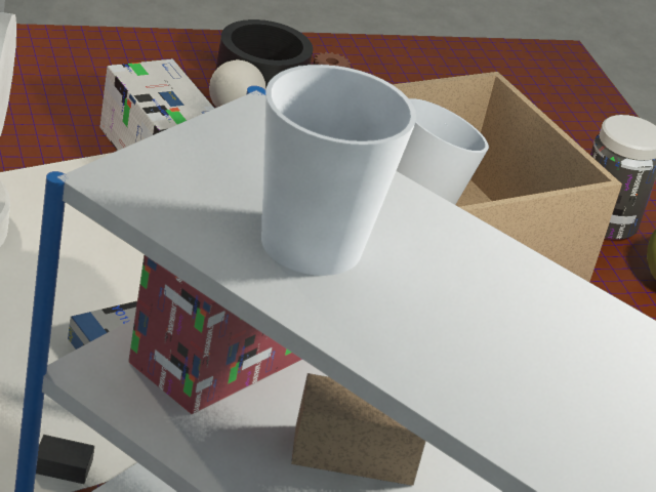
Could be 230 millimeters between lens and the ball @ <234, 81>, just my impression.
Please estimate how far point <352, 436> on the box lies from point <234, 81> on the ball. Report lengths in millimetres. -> 700 millimeters
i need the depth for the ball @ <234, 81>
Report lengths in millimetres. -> 1660 millimeters
